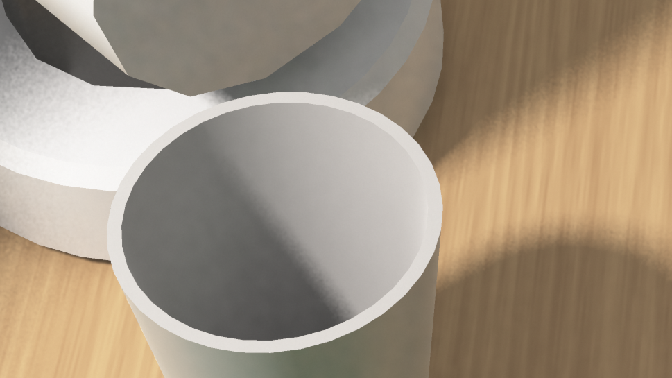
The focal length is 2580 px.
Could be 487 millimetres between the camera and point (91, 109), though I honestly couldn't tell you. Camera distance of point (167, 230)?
~551 millimetres
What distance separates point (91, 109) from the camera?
~618 millimetres
